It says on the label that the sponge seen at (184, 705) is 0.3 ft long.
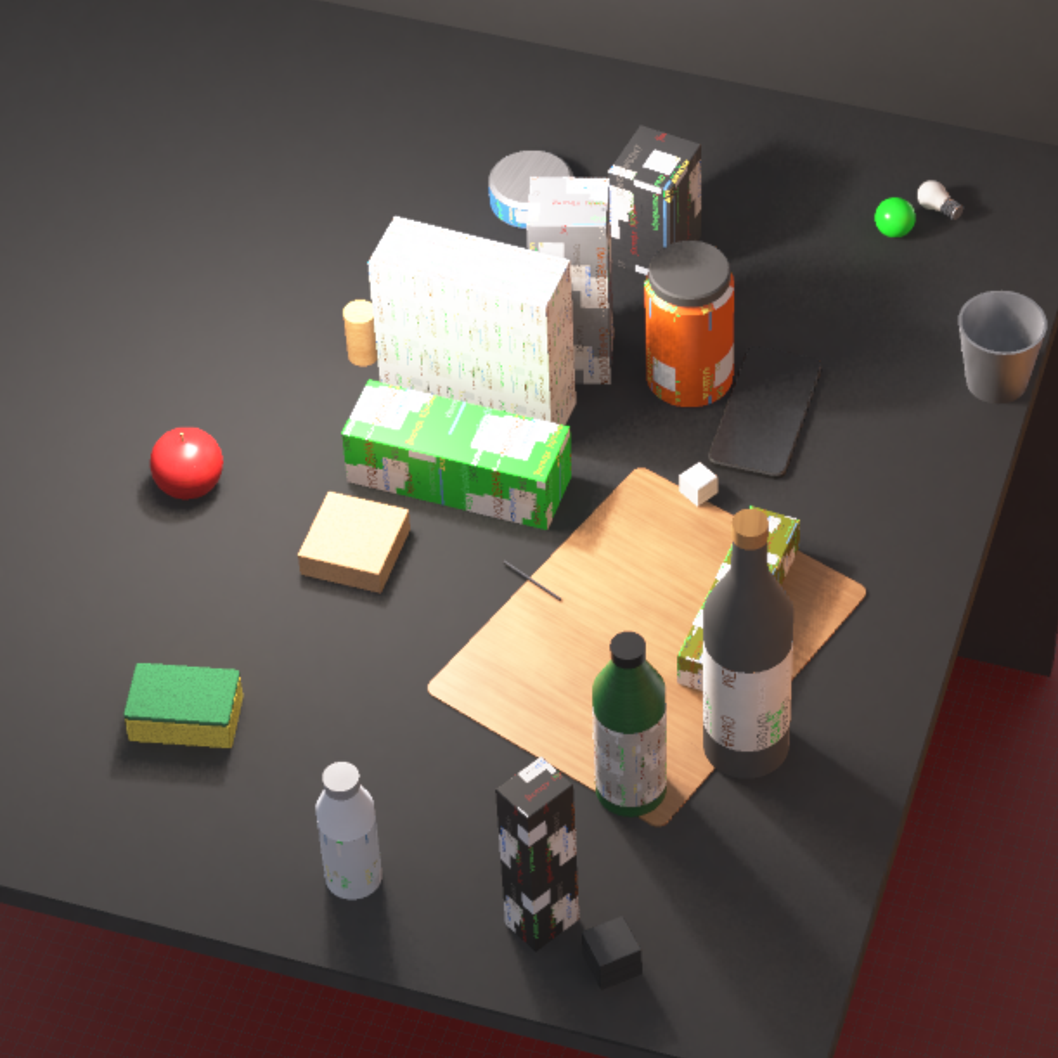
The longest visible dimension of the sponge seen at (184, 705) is 0.3 ft.
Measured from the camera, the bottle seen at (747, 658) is 8.7 ft away.
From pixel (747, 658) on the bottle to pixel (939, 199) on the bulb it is 2.2 ft.
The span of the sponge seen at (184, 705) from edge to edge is 0.2 ft.
